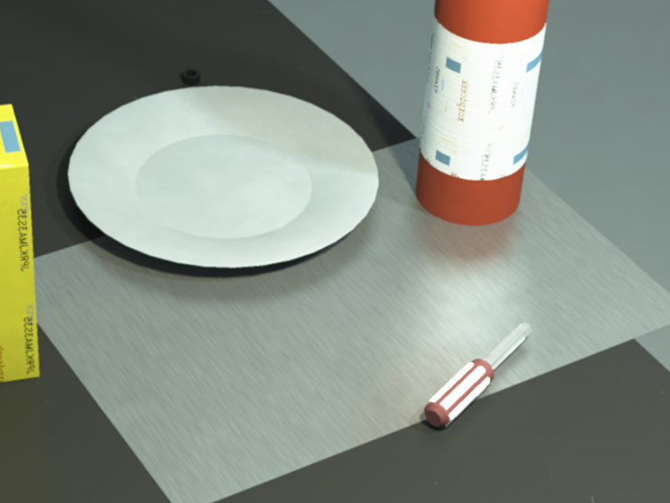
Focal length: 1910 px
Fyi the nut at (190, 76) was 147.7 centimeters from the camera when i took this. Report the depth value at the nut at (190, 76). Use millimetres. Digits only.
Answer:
1477
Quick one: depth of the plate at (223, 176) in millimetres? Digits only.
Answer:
1380
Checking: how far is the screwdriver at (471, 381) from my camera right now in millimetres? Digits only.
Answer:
1198
